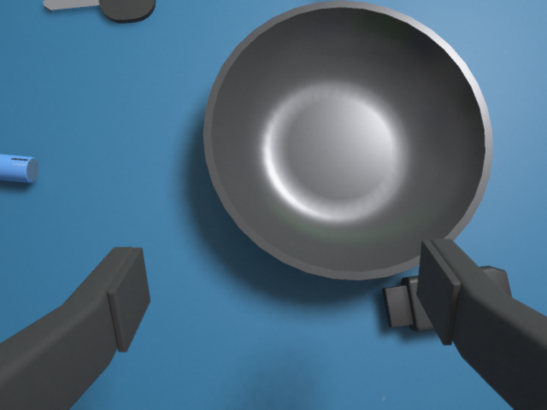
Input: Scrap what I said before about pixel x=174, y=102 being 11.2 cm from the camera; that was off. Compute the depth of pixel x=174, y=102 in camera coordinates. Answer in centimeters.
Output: Close to 19.3 cm.
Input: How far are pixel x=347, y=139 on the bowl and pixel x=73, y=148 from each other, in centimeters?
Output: They're about 11.7 cm apart.
